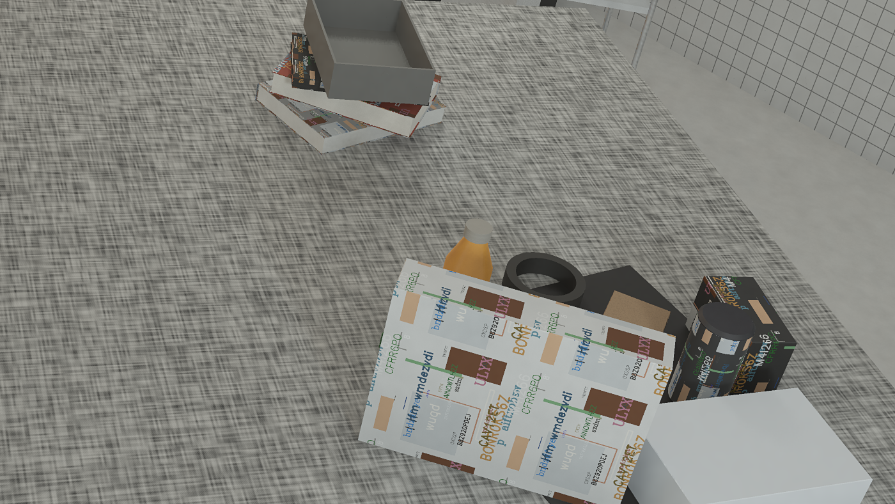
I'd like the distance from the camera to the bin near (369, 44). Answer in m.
Approx. 2.07 m
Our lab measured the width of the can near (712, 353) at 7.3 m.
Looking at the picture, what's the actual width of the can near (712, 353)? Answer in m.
Roughly 0.07 m. The 7.3 m figure must have the wrong number or unit.
